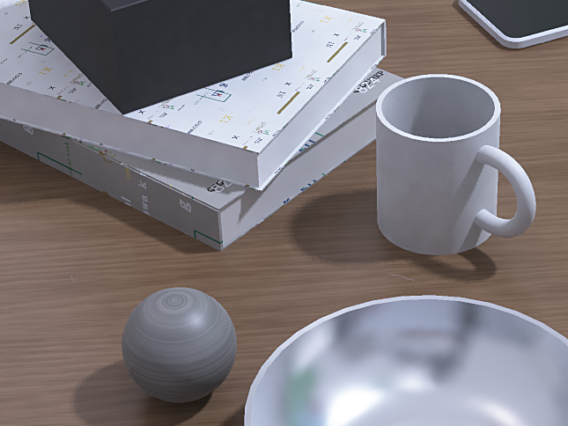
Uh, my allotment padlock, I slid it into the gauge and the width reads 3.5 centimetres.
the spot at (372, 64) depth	103.7 centimetres
